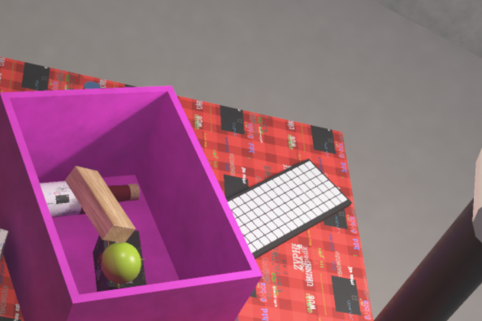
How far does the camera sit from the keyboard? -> ~5.9 ft
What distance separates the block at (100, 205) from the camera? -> ~4.8 ft
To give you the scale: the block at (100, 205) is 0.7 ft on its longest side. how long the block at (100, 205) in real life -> 0.7 ft
